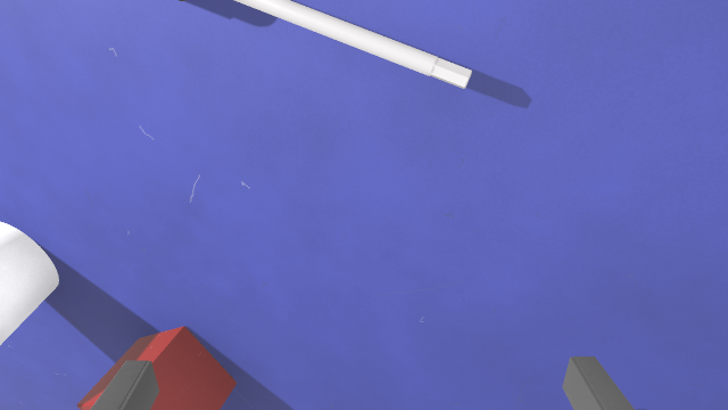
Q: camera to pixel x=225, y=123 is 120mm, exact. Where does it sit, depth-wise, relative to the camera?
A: That's 120mm.
